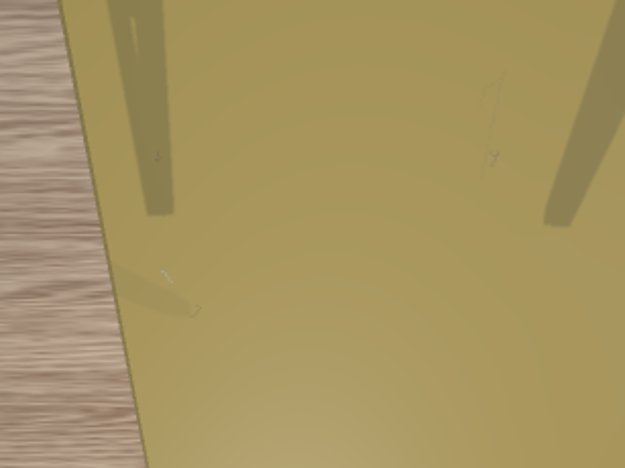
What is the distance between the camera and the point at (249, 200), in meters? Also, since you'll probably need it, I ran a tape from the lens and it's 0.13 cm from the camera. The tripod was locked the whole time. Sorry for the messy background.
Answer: 0.13 cm can't be right. It looks like about 0.128 m.
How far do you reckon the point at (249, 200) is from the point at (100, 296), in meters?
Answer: 0.815 m.
